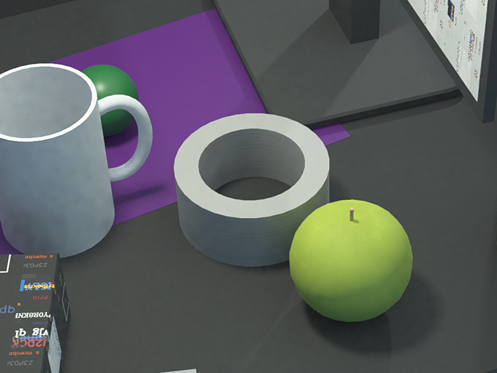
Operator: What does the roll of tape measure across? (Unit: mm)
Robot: Approx. 107 millimeters.
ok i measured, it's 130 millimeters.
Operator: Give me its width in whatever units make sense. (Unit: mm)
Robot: 130 millimeters.
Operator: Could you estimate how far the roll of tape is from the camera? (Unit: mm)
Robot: Approx. 1180 millimeters.
